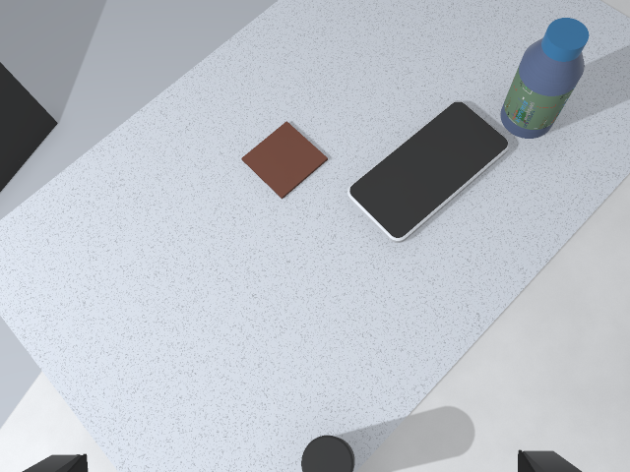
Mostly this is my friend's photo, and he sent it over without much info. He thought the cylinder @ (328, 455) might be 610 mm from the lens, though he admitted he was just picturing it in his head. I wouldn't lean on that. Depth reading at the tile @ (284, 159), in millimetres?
494 mm
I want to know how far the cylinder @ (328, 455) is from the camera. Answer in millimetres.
343 mm
